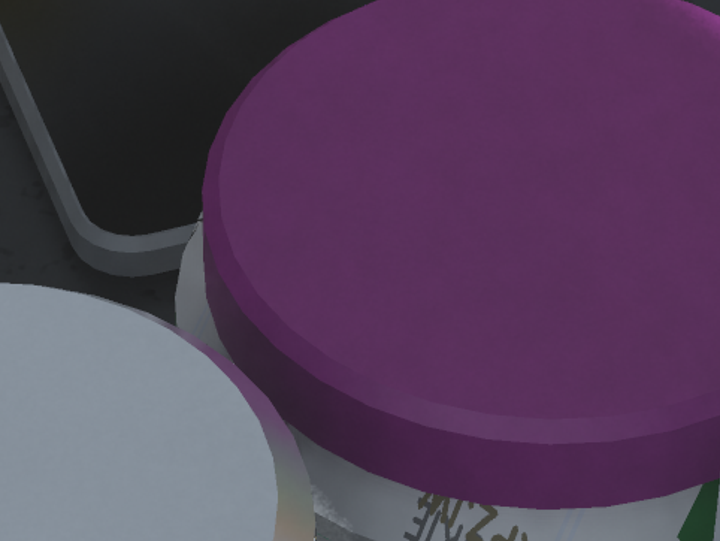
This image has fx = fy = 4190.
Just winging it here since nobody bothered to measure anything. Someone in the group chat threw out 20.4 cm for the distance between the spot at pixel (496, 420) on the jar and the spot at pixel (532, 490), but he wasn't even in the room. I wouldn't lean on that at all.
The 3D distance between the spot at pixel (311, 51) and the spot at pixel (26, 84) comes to 13.5 cm.
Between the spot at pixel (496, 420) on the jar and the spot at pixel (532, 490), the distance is 1.1 cm.
